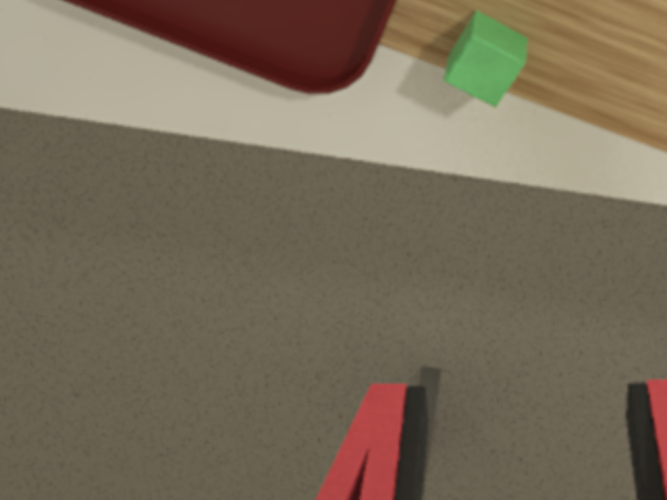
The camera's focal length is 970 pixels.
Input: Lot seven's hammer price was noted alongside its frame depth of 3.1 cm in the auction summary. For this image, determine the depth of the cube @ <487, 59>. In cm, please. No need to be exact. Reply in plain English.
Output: The distance from the camera to the cube @ <487, 59> is 53 cm.
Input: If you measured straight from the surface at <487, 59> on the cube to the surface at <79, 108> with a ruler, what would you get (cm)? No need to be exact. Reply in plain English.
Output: Between the surface at <487, 59> on the cube and the surface at <79, 108>, the distance is 27 cm.
